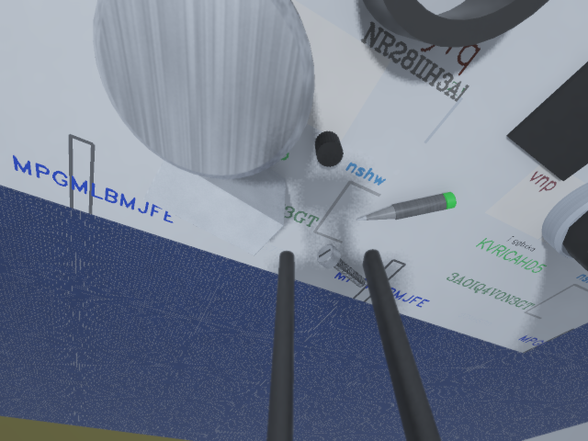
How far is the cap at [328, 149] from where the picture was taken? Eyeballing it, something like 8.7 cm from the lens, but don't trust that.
19.9 cm
